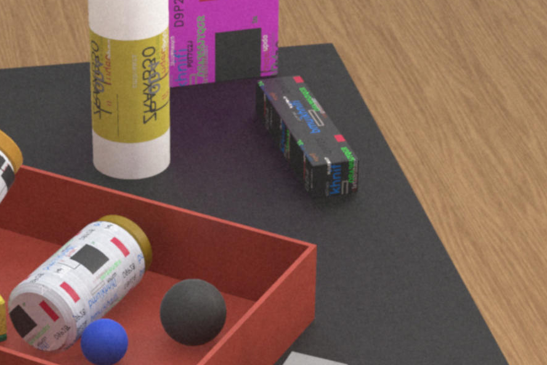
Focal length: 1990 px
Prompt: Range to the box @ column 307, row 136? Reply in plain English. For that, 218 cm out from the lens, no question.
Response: You said it's 218 cm.

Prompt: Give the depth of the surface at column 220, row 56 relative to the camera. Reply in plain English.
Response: That's 237 cm.

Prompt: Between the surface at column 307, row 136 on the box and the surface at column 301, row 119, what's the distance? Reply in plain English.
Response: Straight line: 4 cm.

